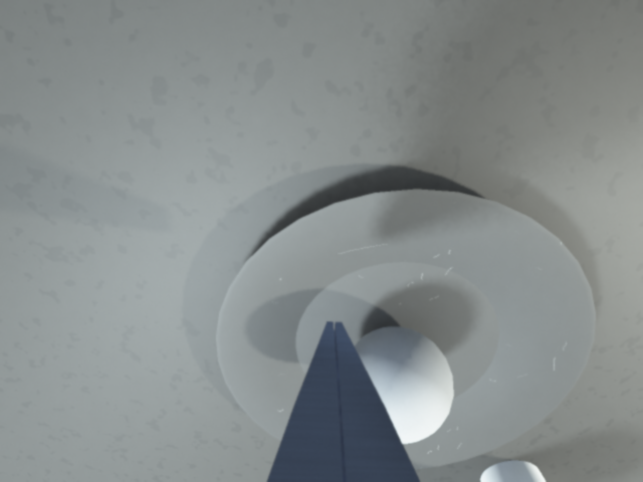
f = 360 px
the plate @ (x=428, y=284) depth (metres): 0.23
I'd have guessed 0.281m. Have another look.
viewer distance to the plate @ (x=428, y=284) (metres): 0.23
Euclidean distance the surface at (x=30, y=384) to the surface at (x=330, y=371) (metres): 0.295
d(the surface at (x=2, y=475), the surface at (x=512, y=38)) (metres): 0.553
